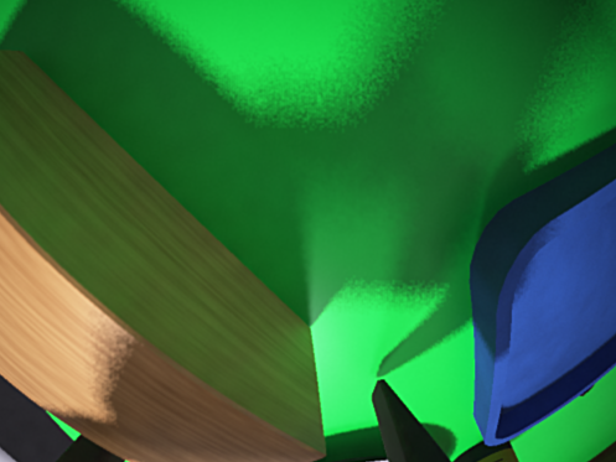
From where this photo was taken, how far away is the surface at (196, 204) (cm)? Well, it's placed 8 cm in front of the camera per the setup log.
The stated value is 8 cm.
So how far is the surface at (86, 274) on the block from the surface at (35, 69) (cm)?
I get 7 cm.
